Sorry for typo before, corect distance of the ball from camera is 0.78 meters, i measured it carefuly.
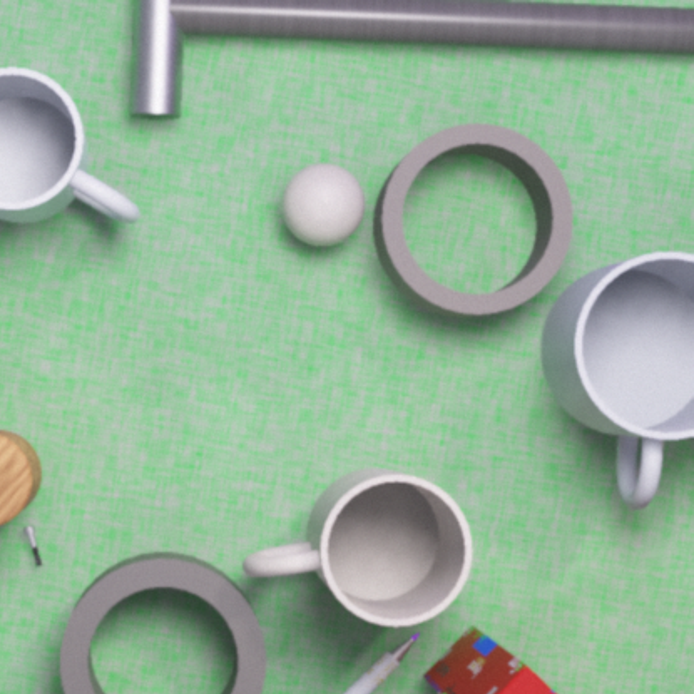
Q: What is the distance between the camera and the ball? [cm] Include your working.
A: Distance = 78.0 cm (given)
No estimate is needed, so the answer is 78.0 cm.
